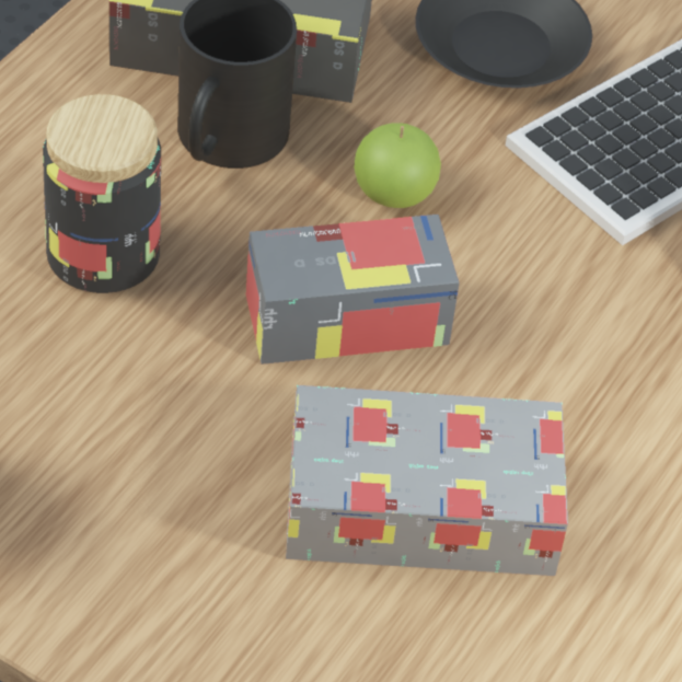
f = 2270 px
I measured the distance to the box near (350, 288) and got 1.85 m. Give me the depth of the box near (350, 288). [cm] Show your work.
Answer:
Distance from the camera ≈ 185.0 cm (from the question)
Answer: 185.0 cm
